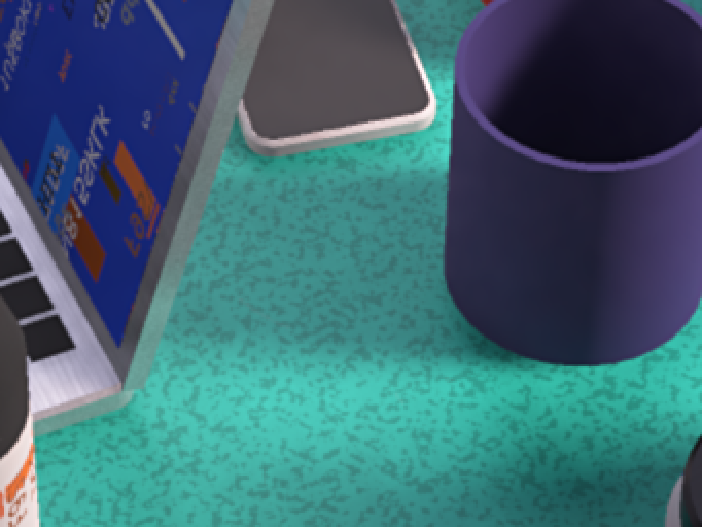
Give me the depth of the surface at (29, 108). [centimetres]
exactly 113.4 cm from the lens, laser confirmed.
113.4 cm

